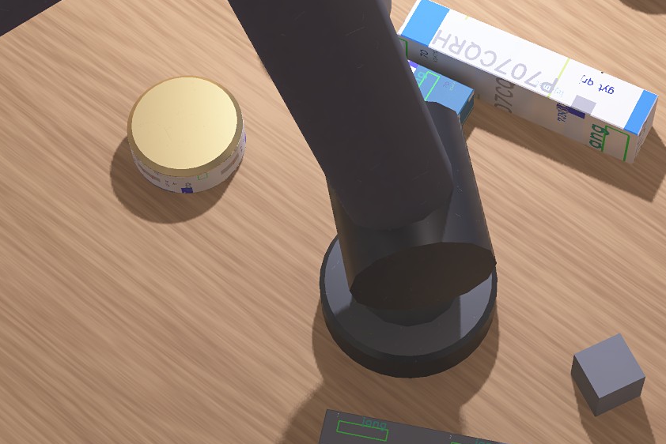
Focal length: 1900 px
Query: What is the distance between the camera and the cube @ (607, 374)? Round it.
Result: 1.3 meters
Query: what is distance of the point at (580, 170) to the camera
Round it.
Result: 1.4 meters
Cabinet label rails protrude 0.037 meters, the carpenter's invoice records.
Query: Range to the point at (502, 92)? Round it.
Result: 1.4 meters
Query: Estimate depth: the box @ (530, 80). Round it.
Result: 1.4 meters
